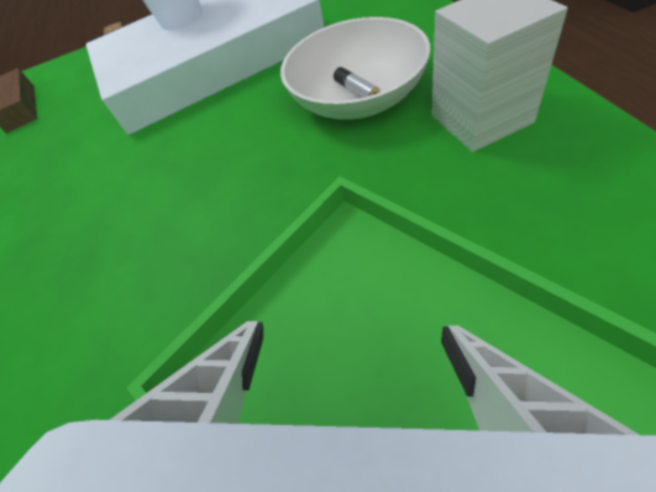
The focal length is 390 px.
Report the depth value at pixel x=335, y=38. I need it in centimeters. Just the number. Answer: 36.5
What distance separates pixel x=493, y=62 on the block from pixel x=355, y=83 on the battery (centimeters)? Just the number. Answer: 13.1
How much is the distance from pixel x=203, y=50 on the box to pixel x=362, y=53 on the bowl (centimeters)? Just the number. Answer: 15.3
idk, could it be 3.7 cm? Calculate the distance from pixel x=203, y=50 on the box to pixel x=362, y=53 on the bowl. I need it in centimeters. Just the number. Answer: 15.3
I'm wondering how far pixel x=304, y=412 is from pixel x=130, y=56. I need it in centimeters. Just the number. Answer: 38.5
